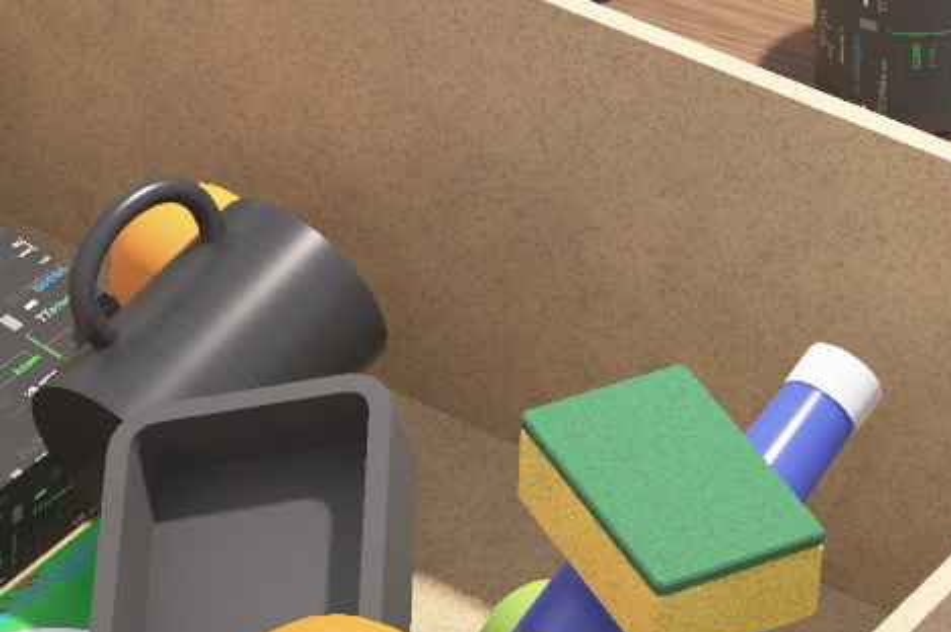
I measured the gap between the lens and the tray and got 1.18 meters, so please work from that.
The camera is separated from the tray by 1.18 meters.
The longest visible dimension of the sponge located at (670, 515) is 0.08 meters.
